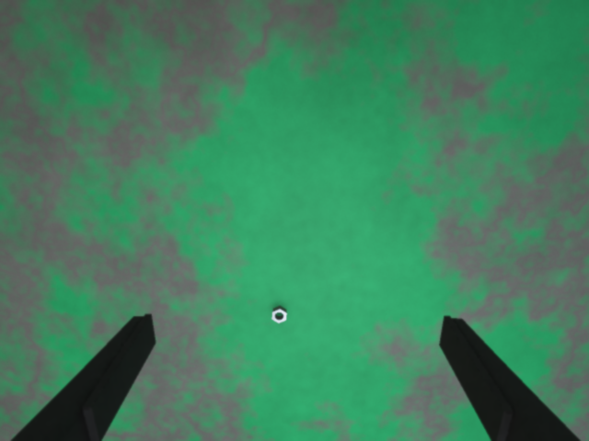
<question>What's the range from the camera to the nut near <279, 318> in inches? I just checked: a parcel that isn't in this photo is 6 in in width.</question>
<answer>10.1 in</answer>
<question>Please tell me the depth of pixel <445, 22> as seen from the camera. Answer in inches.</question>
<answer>7.9 in</answer>
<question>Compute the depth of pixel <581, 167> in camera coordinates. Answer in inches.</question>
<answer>9 in</answer>
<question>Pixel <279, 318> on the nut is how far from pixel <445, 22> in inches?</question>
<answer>8.2 in</answer>
